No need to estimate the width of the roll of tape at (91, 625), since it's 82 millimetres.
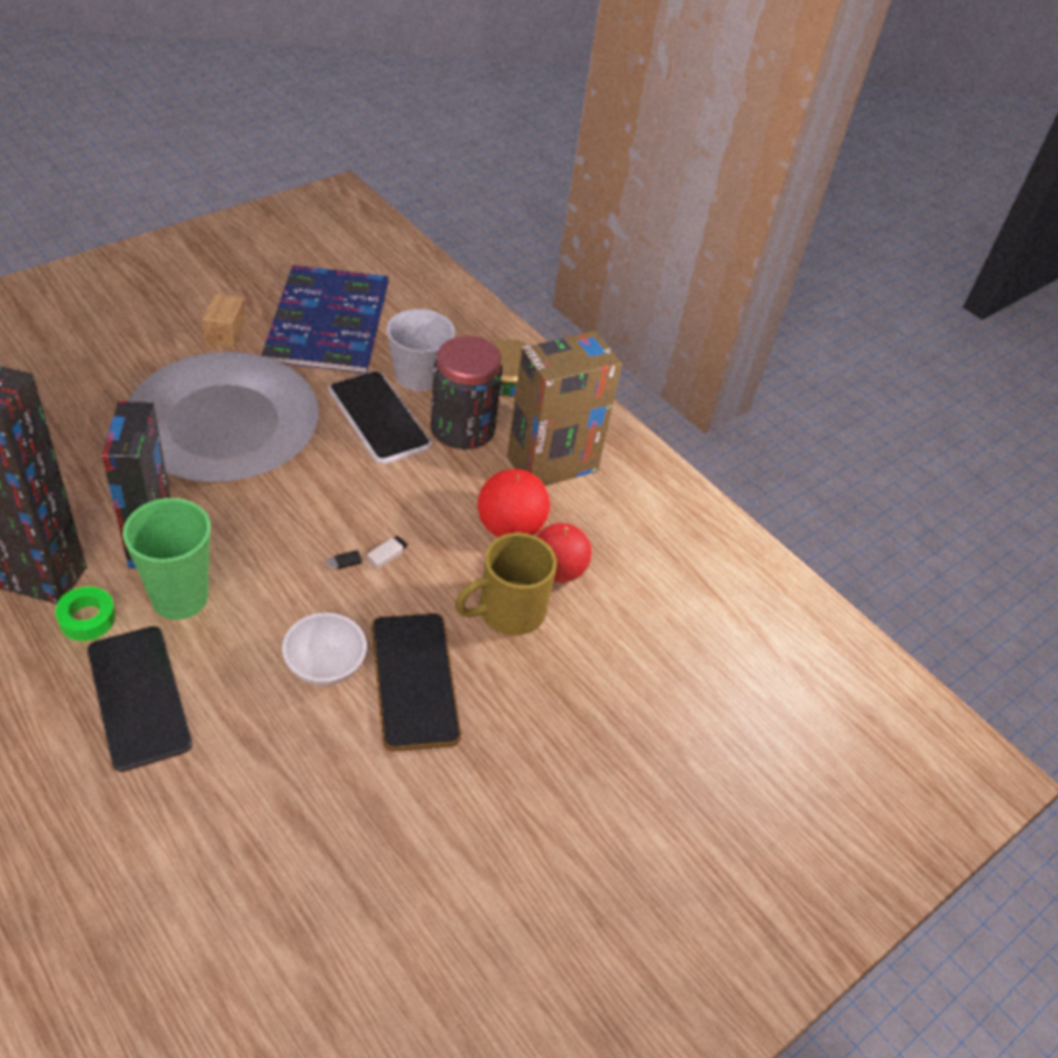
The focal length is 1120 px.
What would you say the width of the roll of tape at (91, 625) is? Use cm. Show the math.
Actual size ≈ 8.2 cm (given)
There's nothing to calculate: the width is 8.2 cm.
